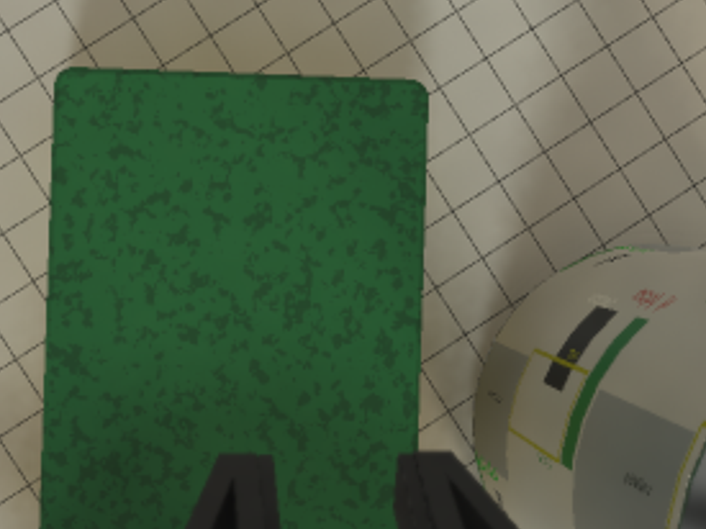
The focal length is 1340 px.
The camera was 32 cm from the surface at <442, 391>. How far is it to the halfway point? 16 cm
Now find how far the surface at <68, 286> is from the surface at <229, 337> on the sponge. 3.4 cm
